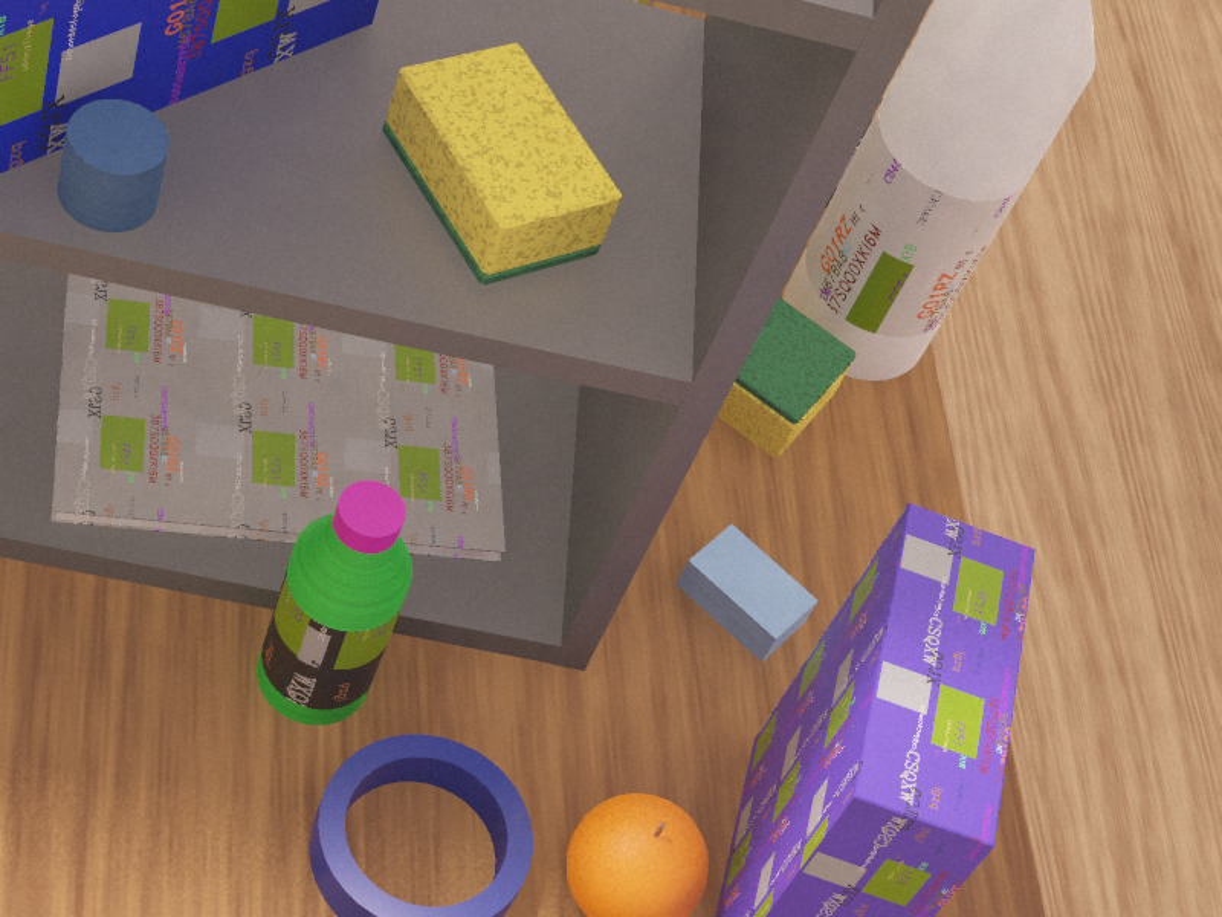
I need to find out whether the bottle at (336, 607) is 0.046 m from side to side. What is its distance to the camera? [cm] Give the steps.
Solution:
Physical size ≈ 5.3 cm
Edge pixels: (283, 583), (394, 620)
Size in pixels = √((394 - 283)² + (620 - 583)²) = 117 px
Focal length ≈ 2440 px
Distance = focal length × physical size / size in pixels = 2440 × 5.3 / 117 = 110.5 cm
